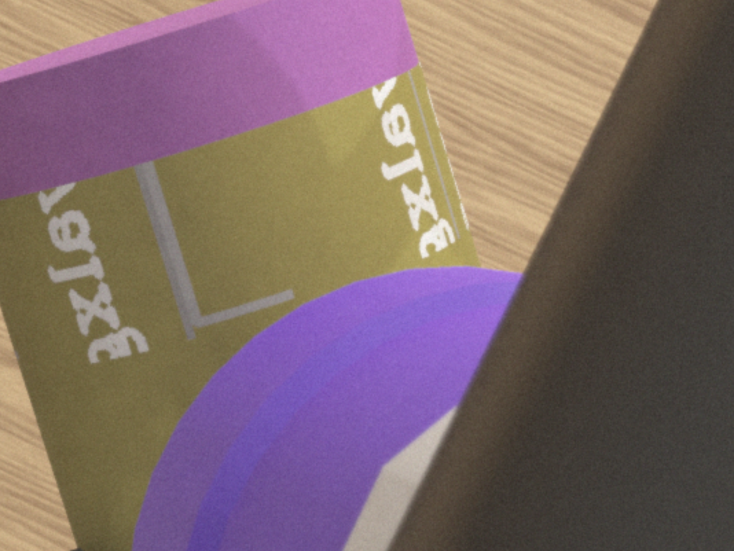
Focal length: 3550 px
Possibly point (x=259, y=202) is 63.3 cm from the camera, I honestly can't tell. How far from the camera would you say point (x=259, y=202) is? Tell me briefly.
45.8 cm.

